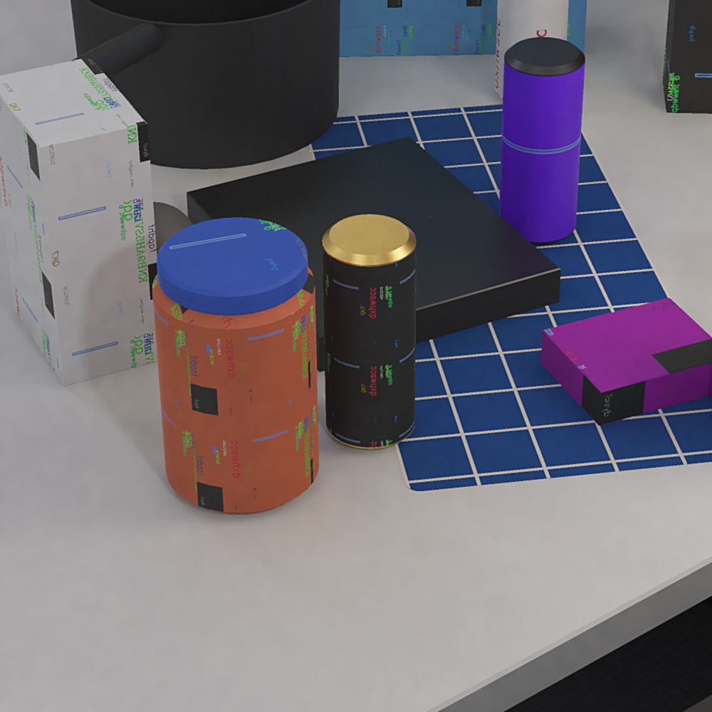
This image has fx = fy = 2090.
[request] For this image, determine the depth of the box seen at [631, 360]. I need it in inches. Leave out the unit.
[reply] 49.5
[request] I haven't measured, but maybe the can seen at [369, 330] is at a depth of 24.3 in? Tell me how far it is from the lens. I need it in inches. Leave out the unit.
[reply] 46.3
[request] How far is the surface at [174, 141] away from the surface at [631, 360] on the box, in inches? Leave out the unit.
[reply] 16.4
